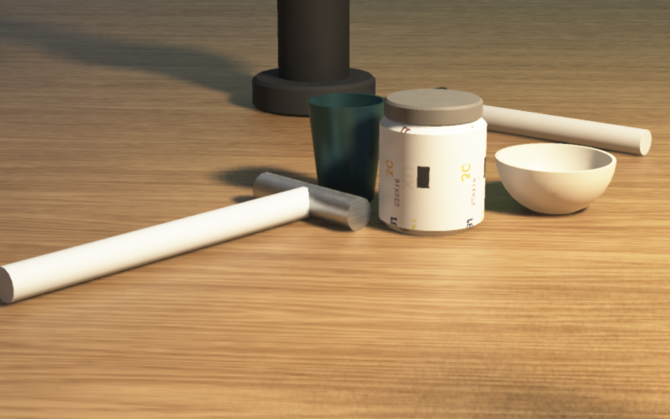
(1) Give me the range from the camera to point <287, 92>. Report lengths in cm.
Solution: 134.7 centimeters
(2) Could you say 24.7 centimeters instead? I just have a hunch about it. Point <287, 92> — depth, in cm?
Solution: 134.7 centimeters
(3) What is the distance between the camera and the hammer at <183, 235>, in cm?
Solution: 88.2 centimeters
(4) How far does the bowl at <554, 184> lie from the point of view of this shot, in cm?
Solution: 96 centimeters
